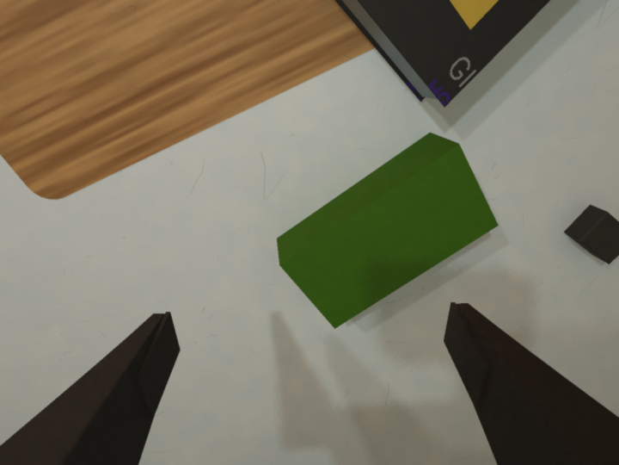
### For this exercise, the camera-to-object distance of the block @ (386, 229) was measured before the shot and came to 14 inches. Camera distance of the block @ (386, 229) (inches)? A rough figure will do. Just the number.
14

